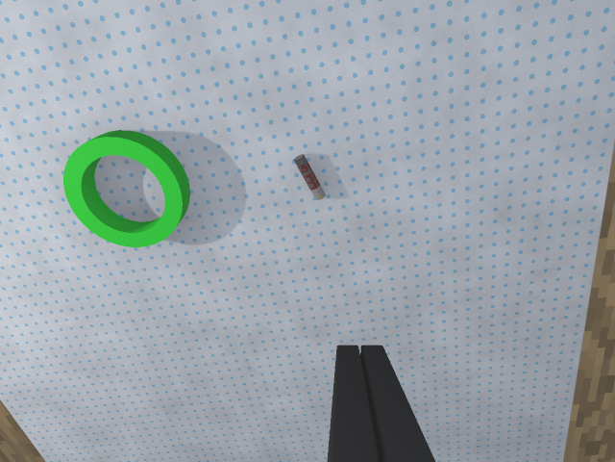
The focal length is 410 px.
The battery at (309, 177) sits 370 mm from the camera.
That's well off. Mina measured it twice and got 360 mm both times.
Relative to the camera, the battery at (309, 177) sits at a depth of 360 mm.
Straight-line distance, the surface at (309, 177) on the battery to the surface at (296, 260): 93 mm.
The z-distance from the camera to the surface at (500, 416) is 502 mm.
